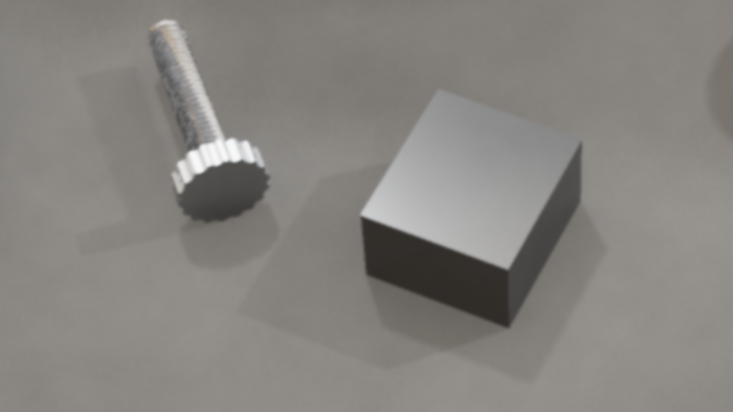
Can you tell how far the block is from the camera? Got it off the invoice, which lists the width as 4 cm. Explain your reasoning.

Physical size = 4.0 cm, as given
Opposite edges: (385, 174), (557, 238)
Apparent size = √((557 − 385)² + (238 − 174)²) = 184 px
Focal length ≈ 2770 px
Distance = focal length × physical size ÷ apparent size = 2770 × 4.0 ÷ 184 = 60.2 cm
